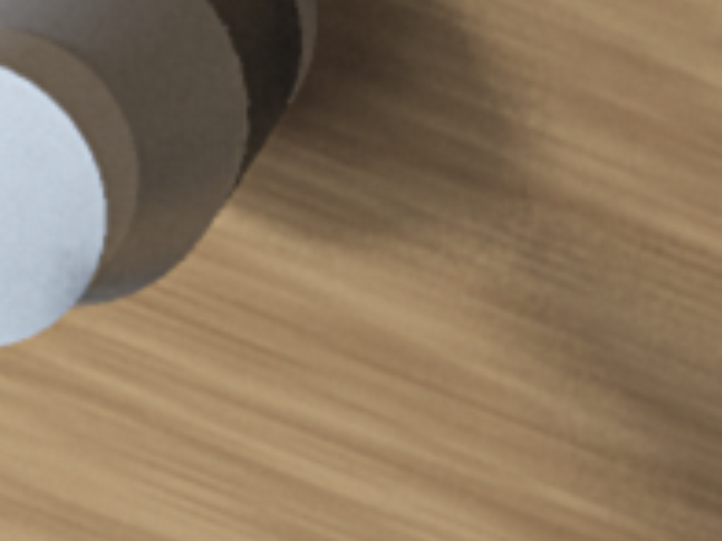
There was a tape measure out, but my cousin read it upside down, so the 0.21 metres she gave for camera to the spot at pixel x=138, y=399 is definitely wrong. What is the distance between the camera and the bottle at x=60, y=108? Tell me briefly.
Looks like 0.161 metres.

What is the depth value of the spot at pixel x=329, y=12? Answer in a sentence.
I'd say 0.25 metres.

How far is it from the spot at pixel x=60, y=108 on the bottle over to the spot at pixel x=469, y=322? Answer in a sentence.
My estimate is 0.115 metres.

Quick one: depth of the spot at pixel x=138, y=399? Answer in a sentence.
It's roughly 0.275 metres from the lens.

